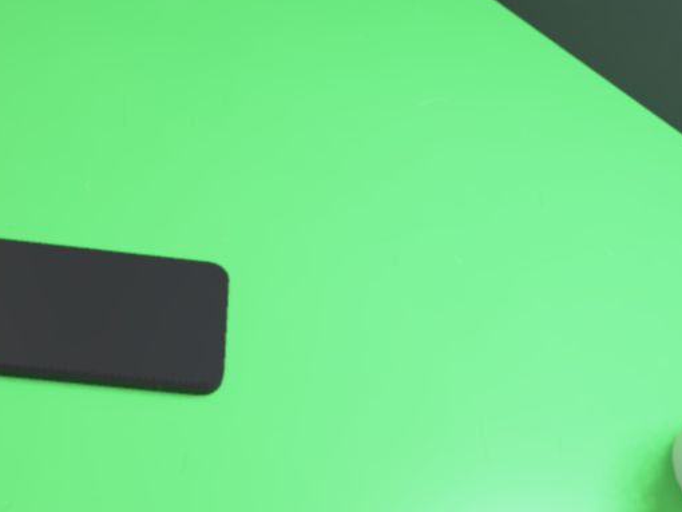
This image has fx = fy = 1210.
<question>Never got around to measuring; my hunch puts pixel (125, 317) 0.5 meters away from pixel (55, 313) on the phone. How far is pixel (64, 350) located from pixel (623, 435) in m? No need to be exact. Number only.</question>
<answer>0.25</answer>
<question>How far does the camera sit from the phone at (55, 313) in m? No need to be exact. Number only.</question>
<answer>0.52</answer>
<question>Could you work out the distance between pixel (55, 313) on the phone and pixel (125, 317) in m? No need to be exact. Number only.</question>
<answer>0.03</answer>
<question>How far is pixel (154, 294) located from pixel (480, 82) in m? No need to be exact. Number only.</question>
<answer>0.25</answer>
